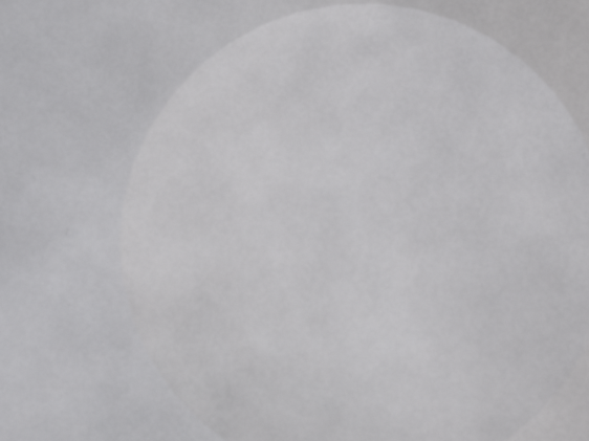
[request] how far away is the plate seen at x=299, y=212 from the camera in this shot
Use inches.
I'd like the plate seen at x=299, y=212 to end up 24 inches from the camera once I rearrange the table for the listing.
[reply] 5.3 inches
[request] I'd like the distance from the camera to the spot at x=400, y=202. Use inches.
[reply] 5.2 inches
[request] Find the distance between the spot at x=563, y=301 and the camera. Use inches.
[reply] 5 inches
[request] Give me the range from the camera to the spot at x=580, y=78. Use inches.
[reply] 5.2 inches
